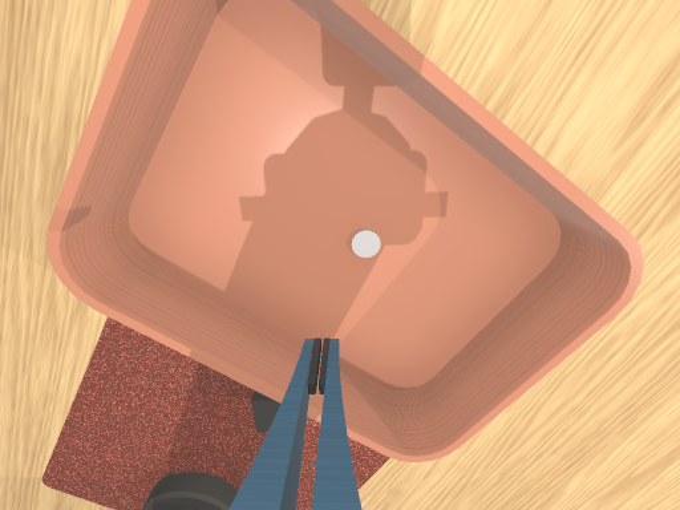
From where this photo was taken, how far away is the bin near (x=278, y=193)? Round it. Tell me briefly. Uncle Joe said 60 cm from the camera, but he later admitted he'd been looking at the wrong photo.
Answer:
Approximately 20 cm.
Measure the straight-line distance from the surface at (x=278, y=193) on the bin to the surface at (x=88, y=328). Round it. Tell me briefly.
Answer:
Straight line: 18 cm.
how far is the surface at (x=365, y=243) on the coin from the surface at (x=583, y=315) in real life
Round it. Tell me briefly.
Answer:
Close to 13 cm.
